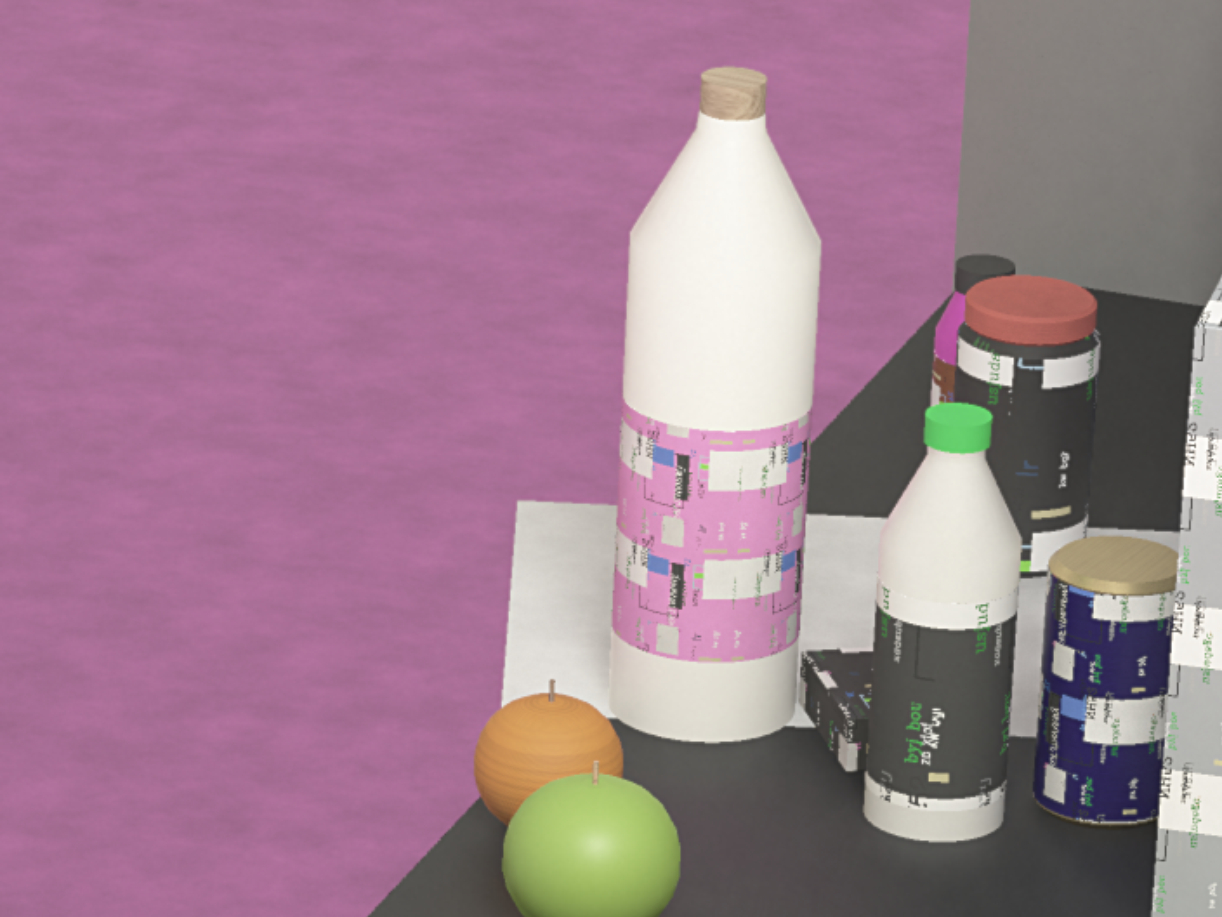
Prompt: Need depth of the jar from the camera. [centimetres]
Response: 404

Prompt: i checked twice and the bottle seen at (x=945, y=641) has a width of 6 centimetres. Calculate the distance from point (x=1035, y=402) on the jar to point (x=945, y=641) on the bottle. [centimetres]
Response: 30

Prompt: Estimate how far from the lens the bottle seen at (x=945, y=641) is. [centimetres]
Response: 348

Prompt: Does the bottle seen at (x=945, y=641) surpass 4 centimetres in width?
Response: yes

